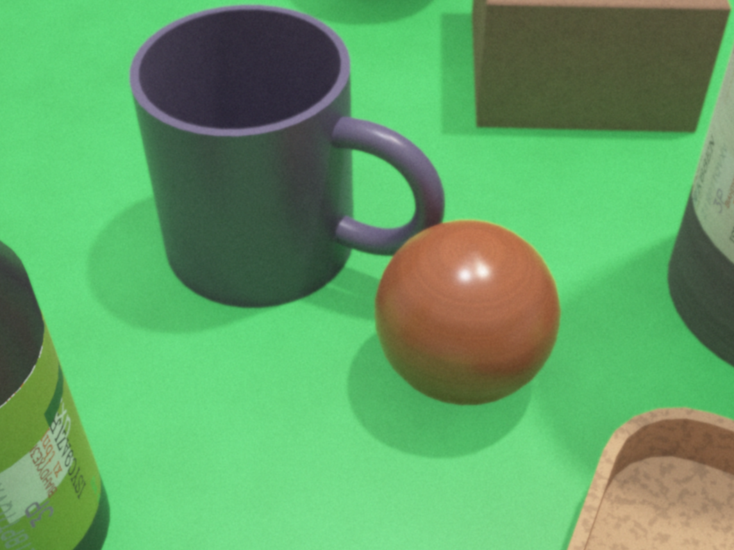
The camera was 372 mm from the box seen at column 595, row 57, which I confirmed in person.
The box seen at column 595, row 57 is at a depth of 372 mm.
